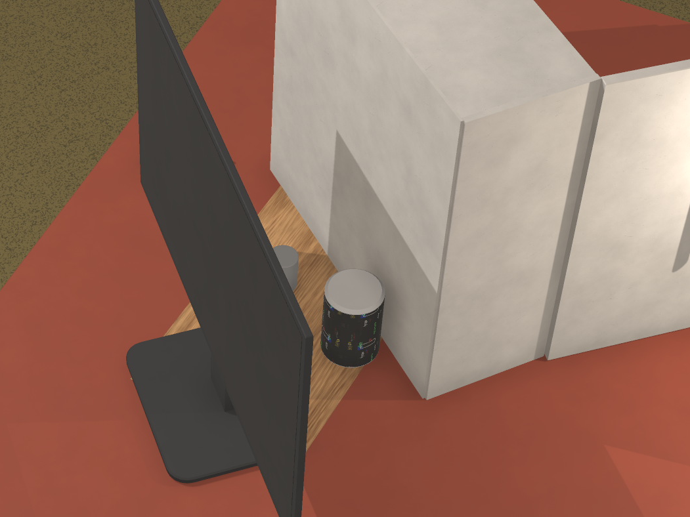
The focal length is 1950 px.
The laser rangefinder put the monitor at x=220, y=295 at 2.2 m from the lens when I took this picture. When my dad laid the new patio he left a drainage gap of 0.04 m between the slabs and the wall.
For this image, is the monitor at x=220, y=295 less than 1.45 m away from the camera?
no
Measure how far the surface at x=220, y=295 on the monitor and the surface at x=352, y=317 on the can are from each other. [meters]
about 0.23 m
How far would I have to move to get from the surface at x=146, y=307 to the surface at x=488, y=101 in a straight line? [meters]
about 0.62 m
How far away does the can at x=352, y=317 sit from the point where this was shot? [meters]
about 2.37 m
